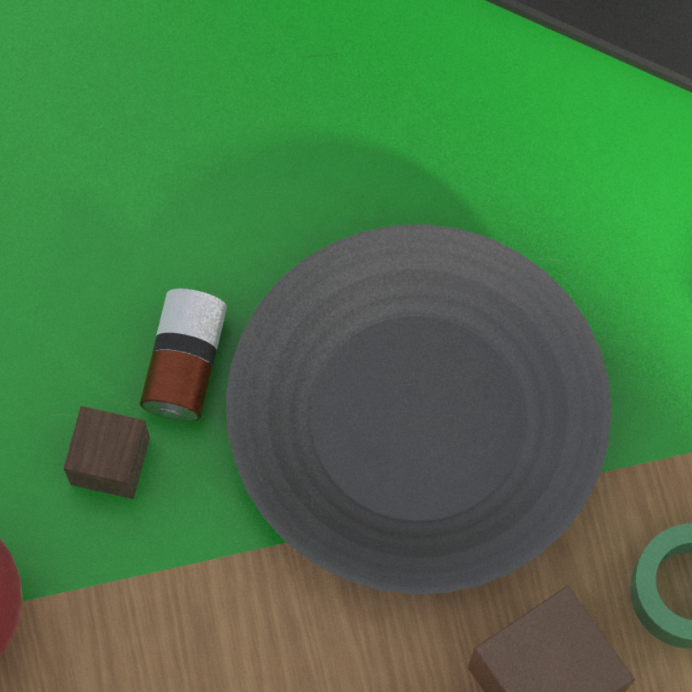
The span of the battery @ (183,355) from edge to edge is 2.5 centimeters.
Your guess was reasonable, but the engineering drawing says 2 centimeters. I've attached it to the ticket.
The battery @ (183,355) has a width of 2 centimeters.
